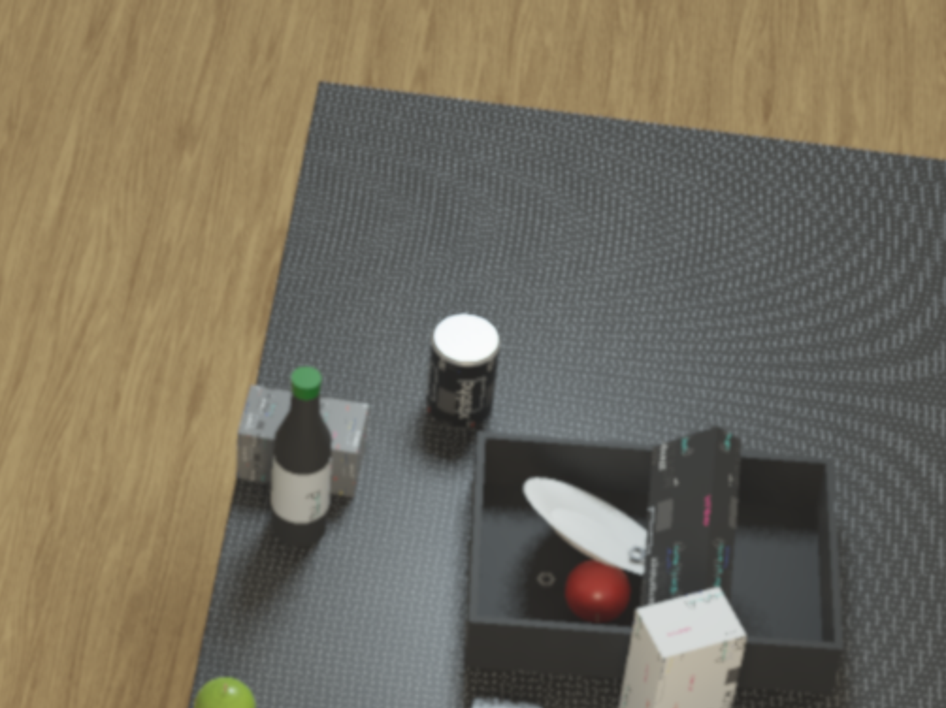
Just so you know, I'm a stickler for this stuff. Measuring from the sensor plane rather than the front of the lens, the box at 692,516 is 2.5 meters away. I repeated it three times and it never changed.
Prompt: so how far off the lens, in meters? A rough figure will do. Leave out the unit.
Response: 2.5

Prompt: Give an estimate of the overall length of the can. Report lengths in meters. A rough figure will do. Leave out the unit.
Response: 0.1

